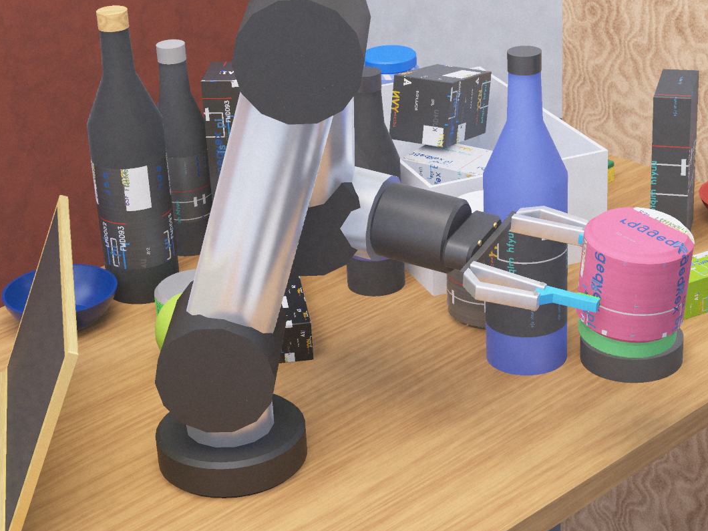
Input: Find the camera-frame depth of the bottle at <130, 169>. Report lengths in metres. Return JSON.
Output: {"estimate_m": 1.65}
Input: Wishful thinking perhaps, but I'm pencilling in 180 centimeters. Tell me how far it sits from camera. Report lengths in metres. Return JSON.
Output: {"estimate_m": 1.65}
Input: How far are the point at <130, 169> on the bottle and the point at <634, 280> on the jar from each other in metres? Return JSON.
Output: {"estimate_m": 0.58}
